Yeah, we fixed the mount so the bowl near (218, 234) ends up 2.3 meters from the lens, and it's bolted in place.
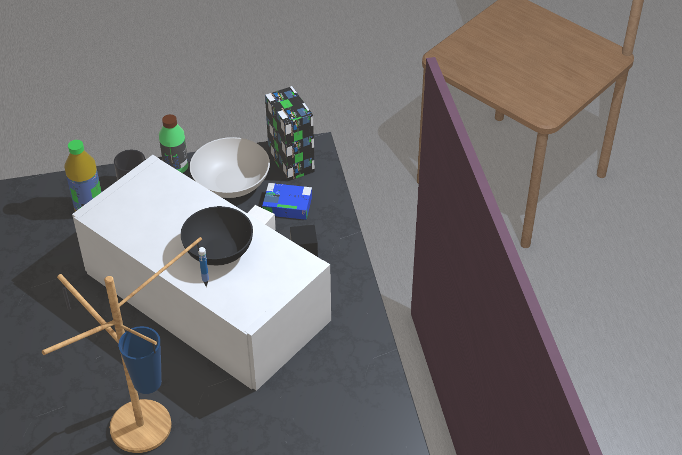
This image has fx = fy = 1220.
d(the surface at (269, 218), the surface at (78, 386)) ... 0.5 meters
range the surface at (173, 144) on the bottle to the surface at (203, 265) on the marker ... 0.6 meters
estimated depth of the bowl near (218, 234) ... 2.3 meters
